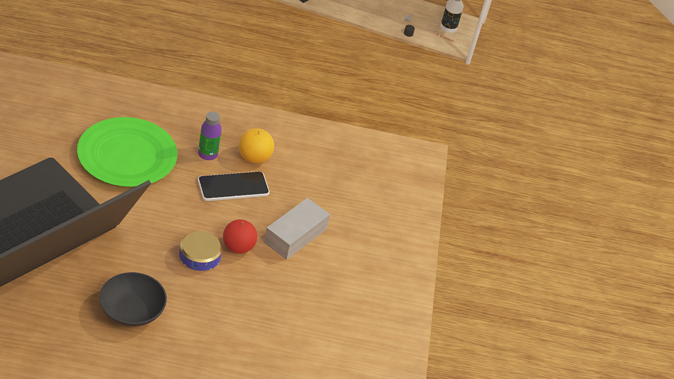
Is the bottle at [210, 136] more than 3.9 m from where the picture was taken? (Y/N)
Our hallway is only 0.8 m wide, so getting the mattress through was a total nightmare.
N
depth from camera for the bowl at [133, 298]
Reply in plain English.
The depth is 2.6 m.
